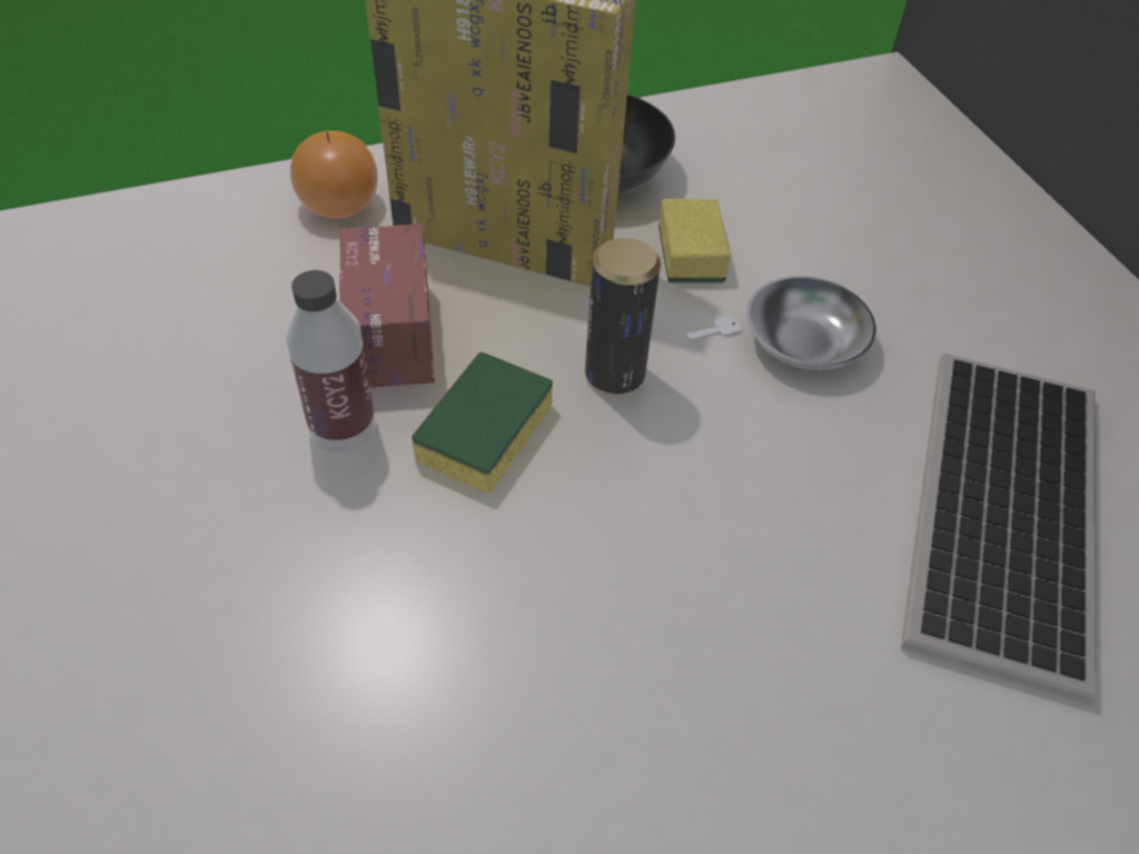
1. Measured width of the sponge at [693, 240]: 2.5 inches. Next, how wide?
2.5 inches
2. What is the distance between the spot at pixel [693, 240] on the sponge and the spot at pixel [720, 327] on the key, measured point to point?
approx. 3.7 inches
